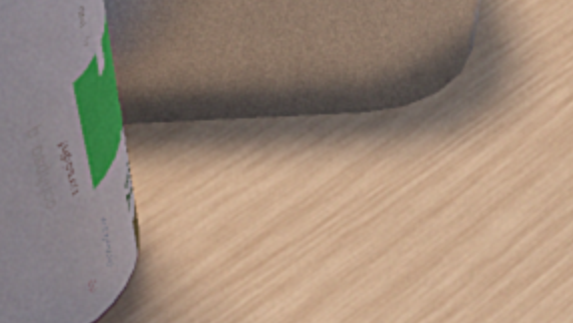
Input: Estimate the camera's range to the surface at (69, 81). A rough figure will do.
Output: 15 centimeters
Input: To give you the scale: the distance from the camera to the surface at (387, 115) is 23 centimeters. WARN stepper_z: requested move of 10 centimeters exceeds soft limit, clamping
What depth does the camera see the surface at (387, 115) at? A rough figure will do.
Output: 23 centimeters
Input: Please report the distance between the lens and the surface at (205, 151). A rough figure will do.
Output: 22 centimeters
